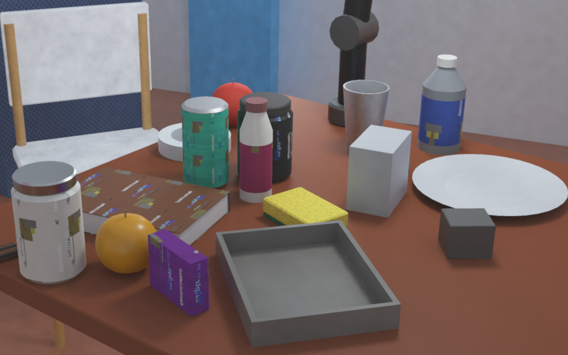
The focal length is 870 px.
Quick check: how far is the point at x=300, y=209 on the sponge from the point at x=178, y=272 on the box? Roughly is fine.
Close to 24 centimetres.
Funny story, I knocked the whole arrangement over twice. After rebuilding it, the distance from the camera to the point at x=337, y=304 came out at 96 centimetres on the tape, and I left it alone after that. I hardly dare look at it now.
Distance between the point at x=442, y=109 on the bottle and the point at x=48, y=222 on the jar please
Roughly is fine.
66 centimetres
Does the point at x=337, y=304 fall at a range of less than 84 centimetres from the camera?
no
